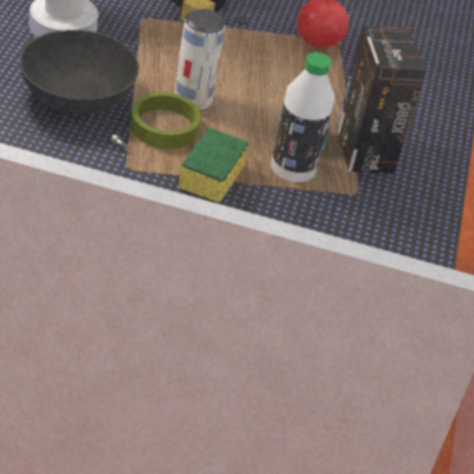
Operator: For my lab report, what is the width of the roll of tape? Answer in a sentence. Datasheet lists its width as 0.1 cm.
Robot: Roughly 0.1 metres. The 0.1 cm figure must have the wrong number or unit.
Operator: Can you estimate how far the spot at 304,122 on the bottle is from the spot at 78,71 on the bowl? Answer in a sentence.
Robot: It's about 0.3 metres.
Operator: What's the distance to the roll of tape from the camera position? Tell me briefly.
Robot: Depth: 1.5 metres.
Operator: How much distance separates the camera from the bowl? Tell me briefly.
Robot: Looks like 1.6 metres.
